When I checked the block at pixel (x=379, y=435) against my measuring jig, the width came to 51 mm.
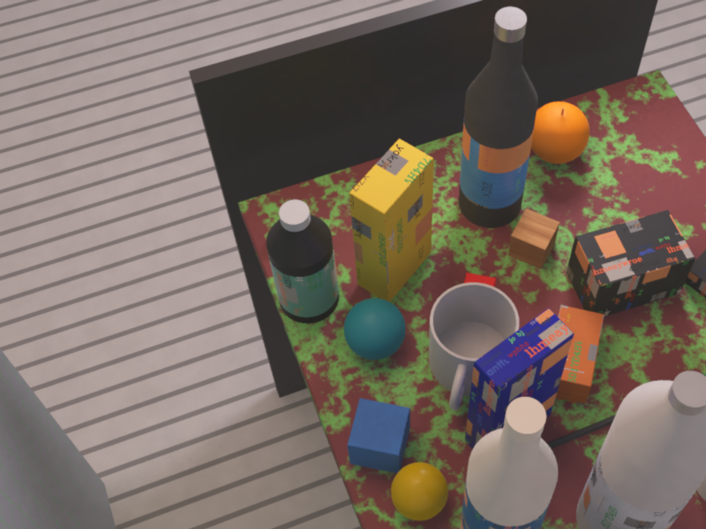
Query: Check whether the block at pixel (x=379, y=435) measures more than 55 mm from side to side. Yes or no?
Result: no
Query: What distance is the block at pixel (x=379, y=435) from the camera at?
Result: Depth: 922 mm.
